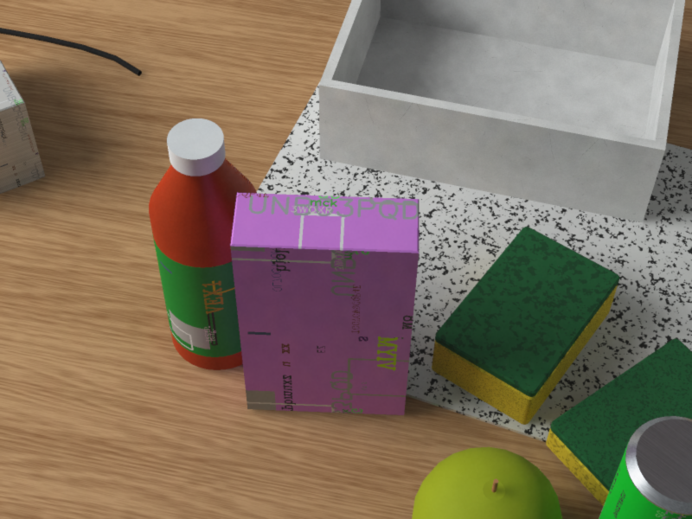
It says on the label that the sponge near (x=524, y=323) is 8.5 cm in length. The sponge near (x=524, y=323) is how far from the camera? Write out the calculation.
Physical span ~ 8.5 cm (given)
Edges: (471, 393), (574, 251)
Span in the image = sqrt((574 - 471)**2 + (393 - 251)**2) = 175 px
Focal length ~ 1220 px
Distance = focal length * physical span / span in the image = 1220 * 8.5 / 175 = 59.3 cm
